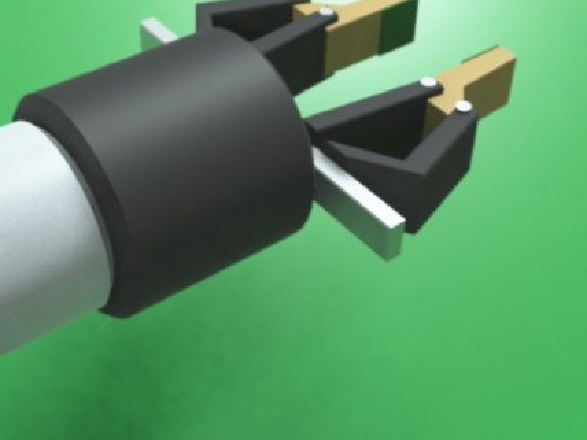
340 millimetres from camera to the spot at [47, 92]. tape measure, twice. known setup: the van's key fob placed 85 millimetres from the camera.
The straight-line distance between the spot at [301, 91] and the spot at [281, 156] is 82 millimetres.
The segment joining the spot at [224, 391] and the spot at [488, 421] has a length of 113 millimetres.
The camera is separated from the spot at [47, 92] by 340 millimetres.
